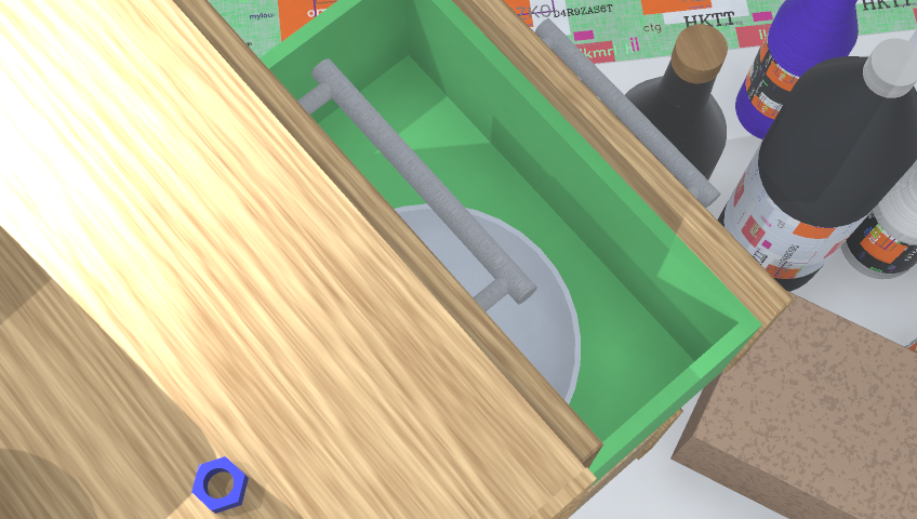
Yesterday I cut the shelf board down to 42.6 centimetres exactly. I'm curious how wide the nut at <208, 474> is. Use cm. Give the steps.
Distance from the camera: about 43.1 cm
Endpoints: (199, 465), (241, 504)
Size in the image = sqrt((241 - 199)^2 + (504 - 465)^2) = 57 px
Focal length: about 1290 px
Actual size = distance from the camera * size in the image / focal length = 43.1 * 57 / 1290 = 1.9 cm
